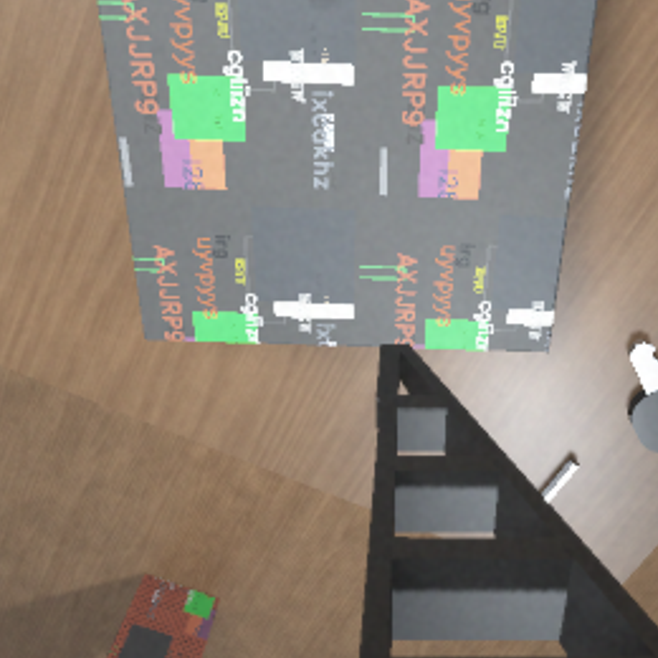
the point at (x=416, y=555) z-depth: 2.7 inches
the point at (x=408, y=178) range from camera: 6 inches
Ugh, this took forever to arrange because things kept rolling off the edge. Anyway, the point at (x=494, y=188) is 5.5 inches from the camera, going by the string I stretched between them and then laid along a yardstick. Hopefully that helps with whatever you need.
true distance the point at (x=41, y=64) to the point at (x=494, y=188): 4.7 inches
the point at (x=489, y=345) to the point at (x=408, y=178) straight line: 2 inches
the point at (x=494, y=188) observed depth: 5.5 inches
